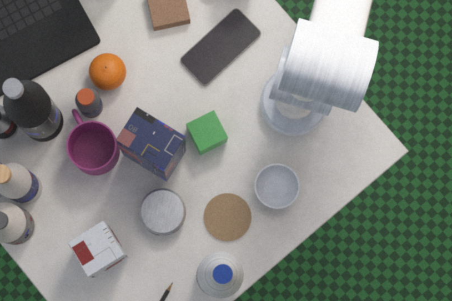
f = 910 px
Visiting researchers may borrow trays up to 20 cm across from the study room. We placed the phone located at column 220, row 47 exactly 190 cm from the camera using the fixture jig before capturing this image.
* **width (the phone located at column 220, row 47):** 8 cm
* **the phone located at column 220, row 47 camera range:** 190 cm
